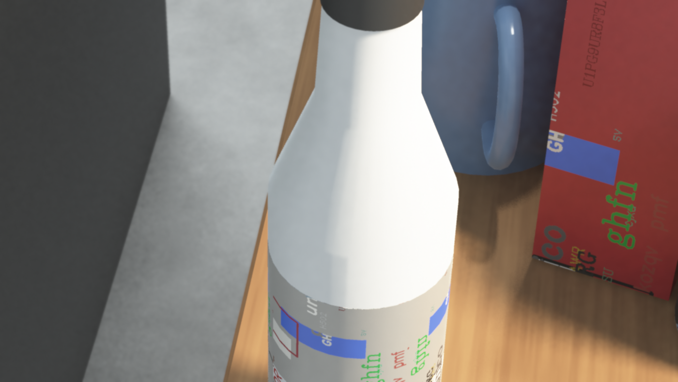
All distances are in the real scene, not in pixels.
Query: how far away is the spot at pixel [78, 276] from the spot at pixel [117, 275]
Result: Around 17.3 cm.
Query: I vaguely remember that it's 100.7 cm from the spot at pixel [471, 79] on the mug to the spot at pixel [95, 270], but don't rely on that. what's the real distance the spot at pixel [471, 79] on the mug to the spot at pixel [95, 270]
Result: Around 109.6 cm.
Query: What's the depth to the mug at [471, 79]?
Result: Around 75.8 cm.
